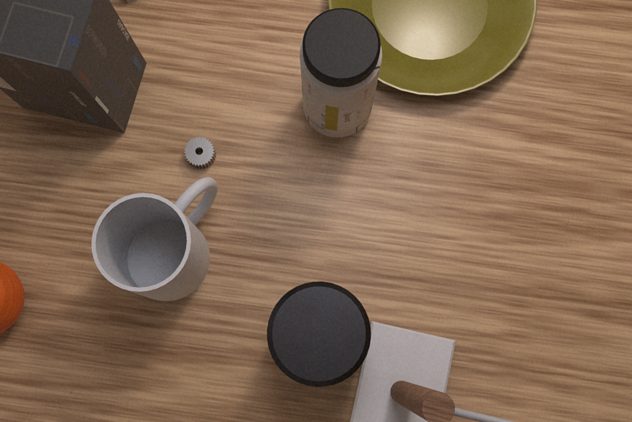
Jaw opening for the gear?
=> Approximately 1 inch.
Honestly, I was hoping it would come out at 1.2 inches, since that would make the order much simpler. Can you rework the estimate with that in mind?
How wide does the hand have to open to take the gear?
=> Approximately 1 inch.
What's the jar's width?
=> Approximately 2.2 inches.
